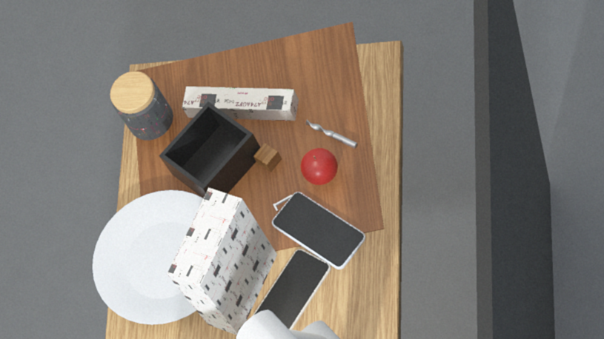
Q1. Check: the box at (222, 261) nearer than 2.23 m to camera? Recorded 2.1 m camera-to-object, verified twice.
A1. yes

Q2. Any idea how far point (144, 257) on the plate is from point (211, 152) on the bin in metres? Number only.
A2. 0.19

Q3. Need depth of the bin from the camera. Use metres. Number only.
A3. 2.36

